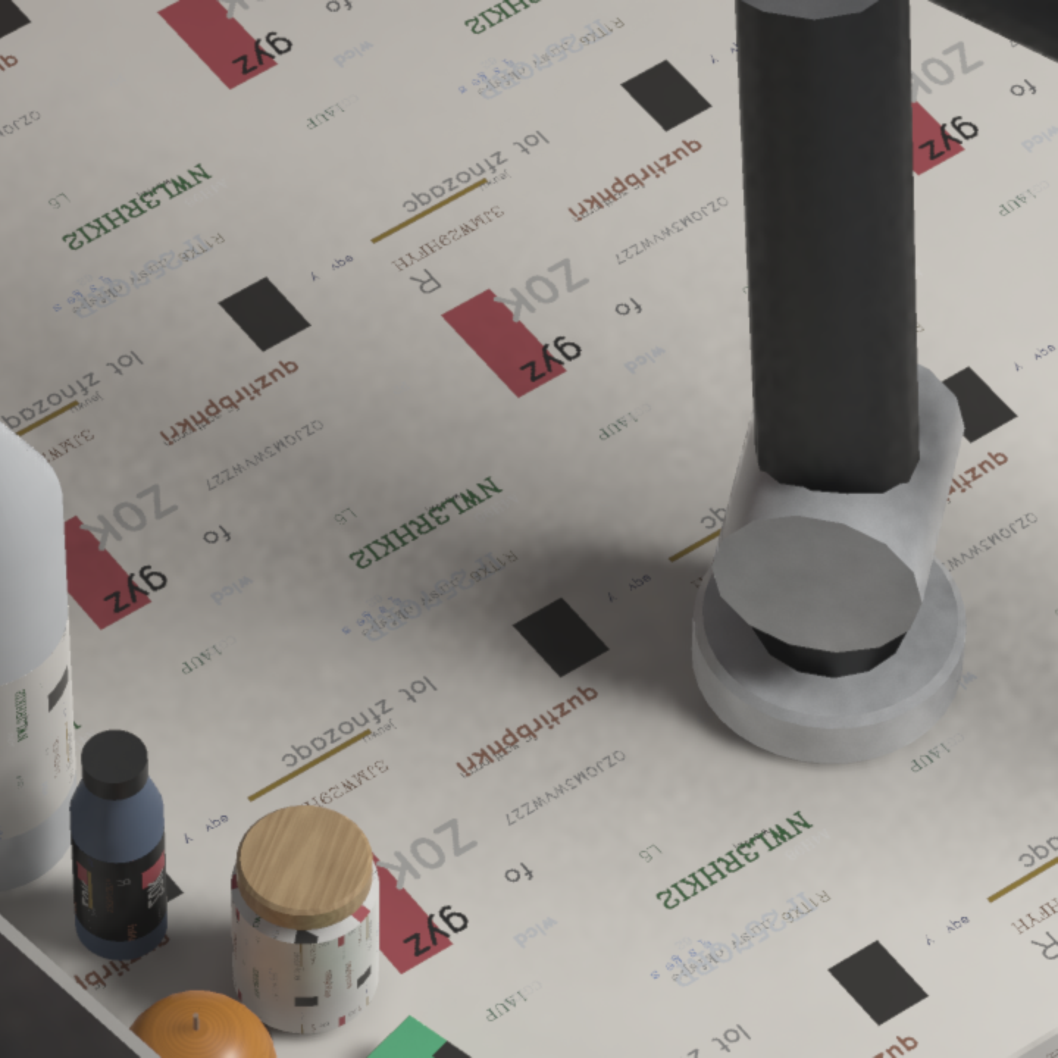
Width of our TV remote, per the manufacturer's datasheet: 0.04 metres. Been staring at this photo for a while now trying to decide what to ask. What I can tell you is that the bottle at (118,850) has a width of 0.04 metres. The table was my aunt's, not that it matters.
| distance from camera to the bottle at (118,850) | 3.48 metres |
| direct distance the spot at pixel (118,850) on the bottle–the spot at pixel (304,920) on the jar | 0.09 metres |
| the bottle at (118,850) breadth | 0.04 metres |
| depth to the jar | 3.45 metres |
